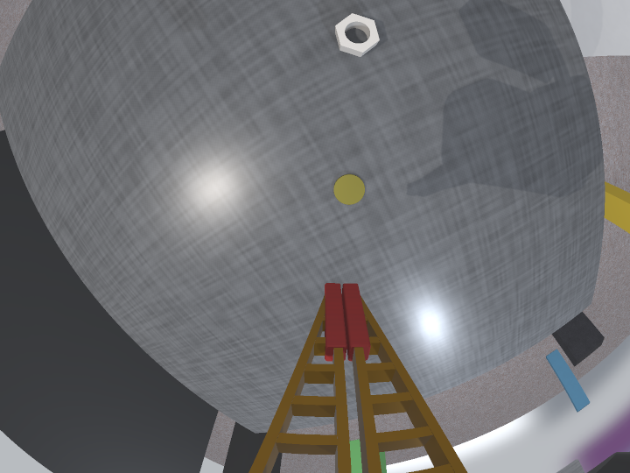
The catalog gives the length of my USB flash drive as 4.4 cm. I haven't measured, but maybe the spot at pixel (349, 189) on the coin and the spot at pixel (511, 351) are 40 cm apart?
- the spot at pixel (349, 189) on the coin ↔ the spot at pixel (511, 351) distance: 33.3 cm
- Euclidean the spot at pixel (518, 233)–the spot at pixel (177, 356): 43 cm
